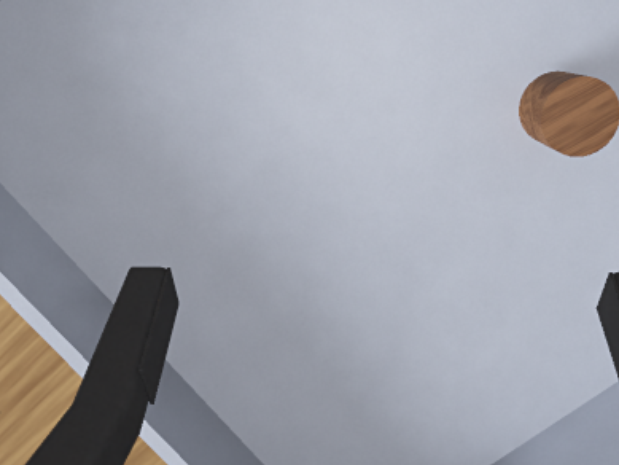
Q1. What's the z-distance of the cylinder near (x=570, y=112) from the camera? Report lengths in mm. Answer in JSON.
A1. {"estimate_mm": 198}

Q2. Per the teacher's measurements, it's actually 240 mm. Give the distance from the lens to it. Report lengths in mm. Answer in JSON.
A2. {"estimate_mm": 240}

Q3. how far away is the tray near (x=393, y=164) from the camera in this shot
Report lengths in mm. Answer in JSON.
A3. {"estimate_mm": 275}

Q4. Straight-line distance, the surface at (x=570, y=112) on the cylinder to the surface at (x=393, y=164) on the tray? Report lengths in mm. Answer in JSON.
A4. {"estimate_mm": 69}

